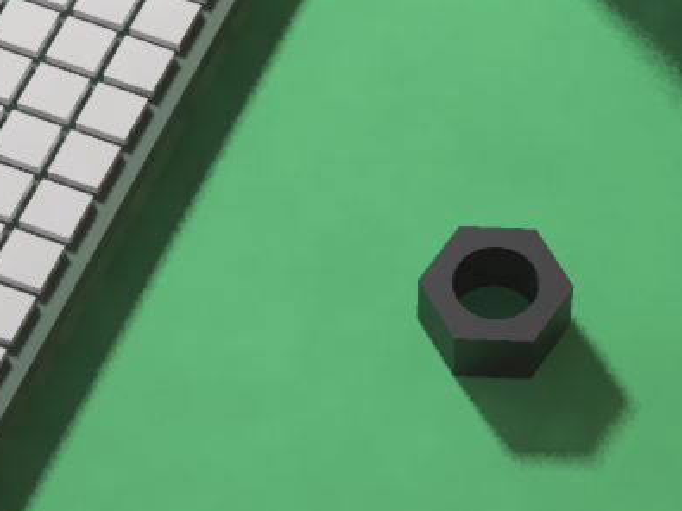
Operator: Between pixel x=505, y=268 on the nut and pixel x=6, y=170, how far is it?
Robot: Approx. 0.15 meters
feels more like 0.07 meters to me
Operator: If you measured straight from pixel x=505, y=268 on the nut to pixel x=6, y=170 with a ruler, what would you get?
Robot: Approx. 0.15 meters
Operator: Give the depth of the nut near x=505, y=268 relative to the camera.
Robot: Approx. 1.02 meters
